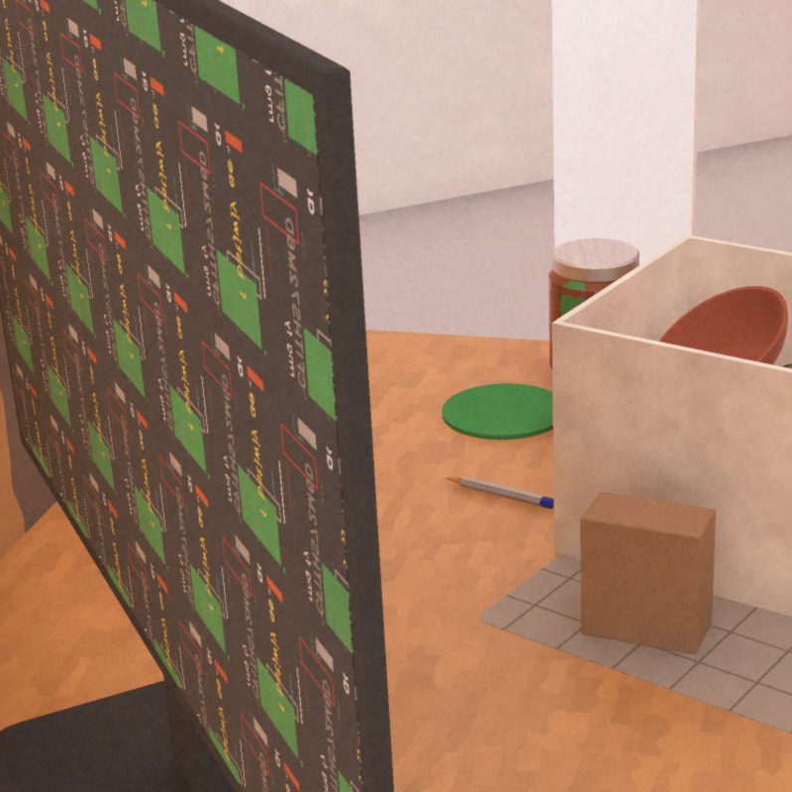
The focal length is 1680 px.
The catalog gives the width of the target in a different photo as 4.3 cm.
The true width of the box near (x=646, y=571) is 8.2 cm.
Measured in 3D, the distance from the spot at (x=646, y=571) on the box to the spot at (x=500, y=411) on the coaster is 36.2 cm.
